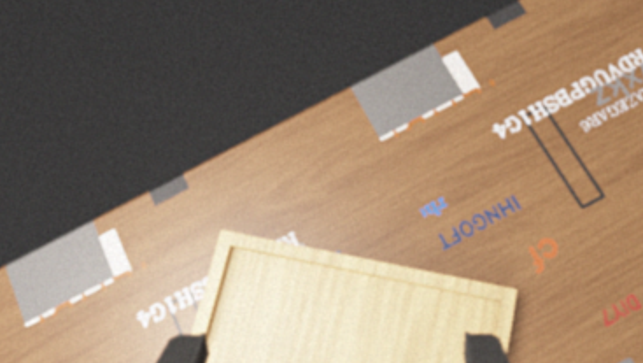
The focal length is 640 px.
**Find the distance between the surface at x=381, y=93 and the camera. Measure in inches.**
15.3

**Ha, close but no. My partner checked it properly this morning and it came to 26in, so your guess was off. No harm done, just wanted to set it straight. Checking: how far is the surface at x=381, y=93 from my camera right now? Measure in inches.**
26

